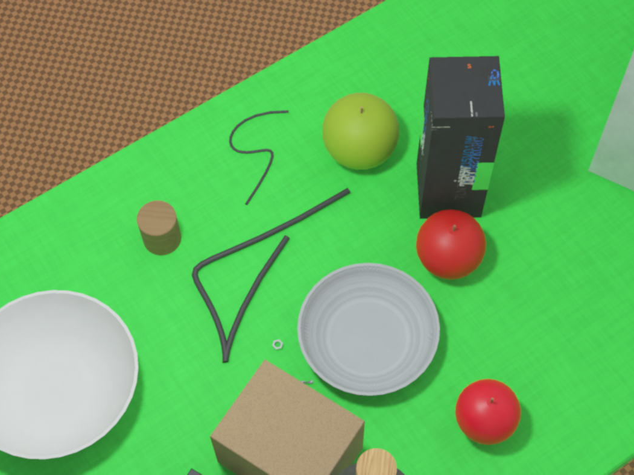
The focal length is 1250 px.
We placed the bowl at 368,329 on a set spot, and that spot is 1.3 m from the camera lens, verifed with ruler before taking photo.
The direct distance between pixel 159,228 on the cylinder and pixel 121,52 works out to 1.256 m.
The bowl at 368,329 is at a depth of 1.3 m.
